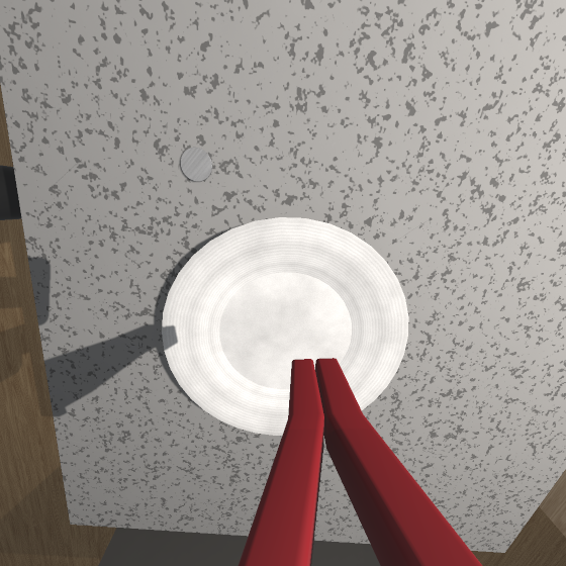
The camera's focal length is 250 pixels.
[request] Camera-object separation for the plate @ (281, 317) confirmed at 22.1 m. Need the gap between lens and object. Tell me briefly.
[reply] I think there's been a mix-up: it looks like 22.1 centimetres, not 22.1 m.
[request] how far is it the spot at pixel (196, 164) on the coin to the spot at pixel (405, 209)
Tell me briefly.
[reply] It comes to 16.6 centimetres.
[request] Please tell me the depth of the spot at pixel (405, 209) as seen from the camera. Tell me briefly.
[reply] 19.8 centimetres.
